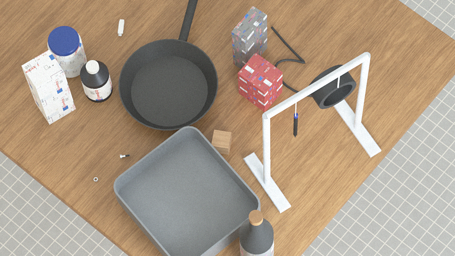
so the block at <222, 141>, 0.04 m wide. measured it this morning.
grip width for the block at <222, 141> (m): 0.04
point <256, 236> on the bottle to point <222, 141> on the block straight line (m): 0.32
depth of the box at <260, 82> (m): 3.07
